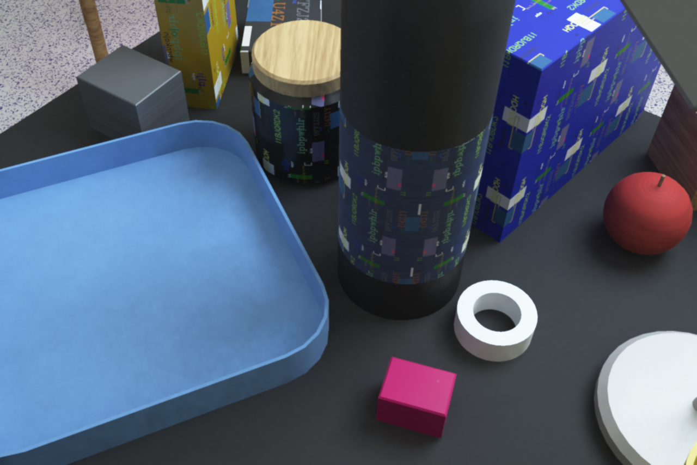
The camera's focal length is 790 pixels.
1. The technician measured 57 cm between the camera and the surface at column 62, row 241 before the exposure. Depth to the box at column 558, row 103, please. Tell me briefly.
51.4 cm.
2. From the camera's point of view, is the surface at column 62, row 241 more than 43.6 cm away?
Yes.
